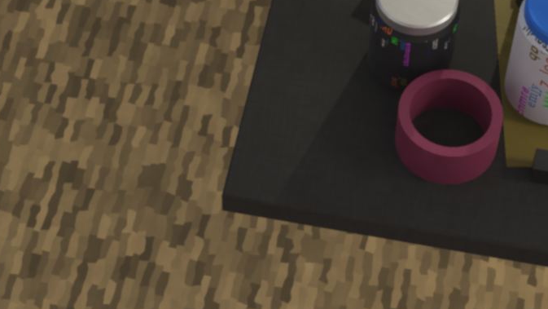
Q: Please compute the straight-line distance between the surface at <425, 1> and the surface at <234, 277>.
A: Approximately 0.94 m
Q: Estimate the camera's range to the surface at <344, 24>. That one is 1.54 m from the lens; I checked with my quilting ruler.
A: 1.54 m
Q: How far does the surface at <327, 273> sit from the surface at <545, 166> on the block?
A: Approximately 0.9 m
